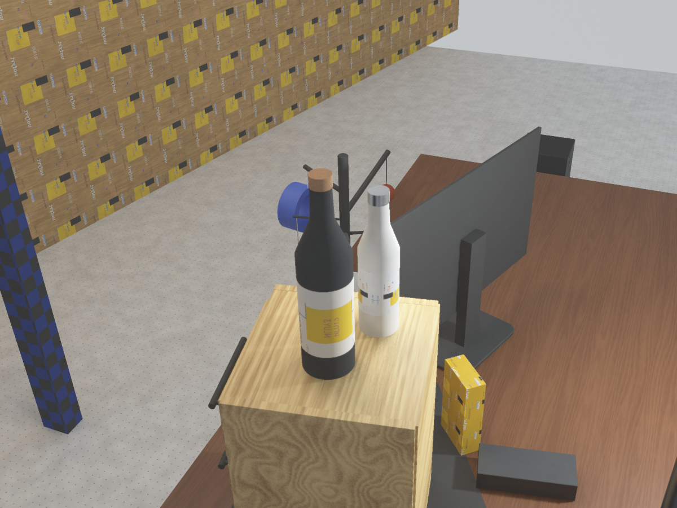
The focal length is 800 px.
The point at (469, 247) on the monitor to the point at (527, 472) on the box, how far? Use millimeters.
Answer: 452
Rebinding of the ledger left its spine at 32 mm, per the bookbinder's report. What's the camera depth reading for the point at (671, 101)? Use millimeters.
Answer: 4838
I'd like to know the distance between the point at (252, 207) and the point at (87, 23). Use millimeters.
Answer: 1108
